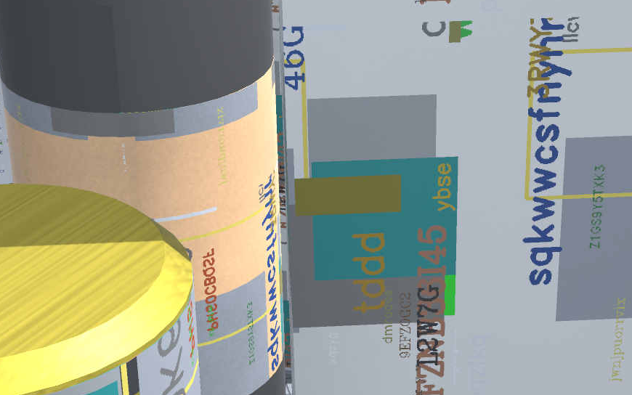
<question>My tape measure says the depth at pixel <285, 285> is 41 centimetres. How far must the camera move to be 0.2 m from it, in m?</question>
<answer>0.21 m.</answer>
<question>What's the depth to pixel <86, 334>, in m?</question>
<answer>About 0.213 m.</answer>
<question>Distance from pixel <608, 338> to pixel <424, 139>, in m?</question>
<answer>About 0.053 m.</answer>
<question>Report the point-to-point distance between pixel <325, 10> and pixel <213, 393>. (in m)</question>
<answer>About 0.127 m.</answer>
